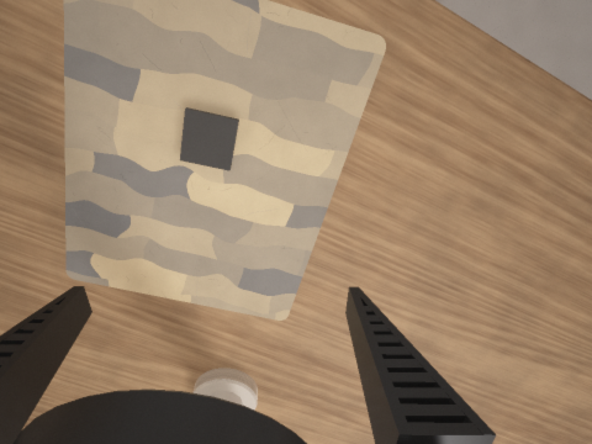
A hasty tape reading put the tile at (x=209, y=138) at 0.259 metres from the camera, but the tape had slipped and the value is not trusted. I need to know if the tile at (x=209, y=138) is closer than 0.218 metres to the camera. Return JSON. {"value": false}
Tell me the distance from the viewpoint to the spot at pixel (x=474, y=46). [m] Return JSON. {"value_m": 0.302}
